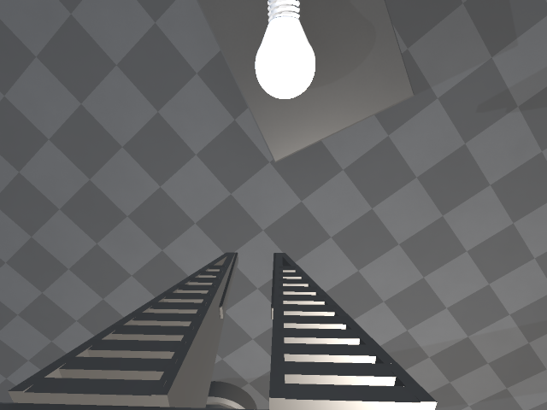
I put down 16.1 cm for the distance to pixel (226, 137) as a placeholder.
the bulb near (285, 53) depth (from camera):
10.6 cm.
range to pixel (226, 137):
20.8 cm.
